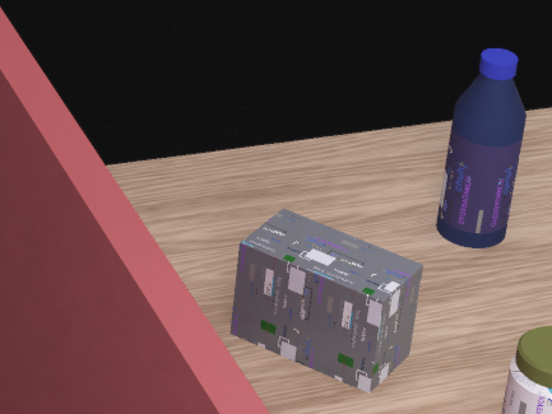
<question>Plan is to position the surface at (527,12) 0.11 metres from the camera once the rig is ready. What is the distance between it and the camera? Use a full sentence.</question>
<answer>The depth at the surface at (527,12) is 4.22 metres.</answer>
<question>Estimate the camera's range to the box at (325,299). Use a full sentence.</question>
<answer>The distance from the camera to the box at (325,299) is 1.7 metres.</answer>
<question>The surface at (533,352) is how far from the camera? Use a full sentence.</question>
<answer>Seen from the camera, the surface at (533,352) lies at a depth of 1.53 metres.</answer>
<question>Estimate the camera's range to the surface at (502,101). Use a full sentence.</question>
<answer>Seen from the camera, the surface at (502,101) lies at a depth of 1.84 metres.</answer>
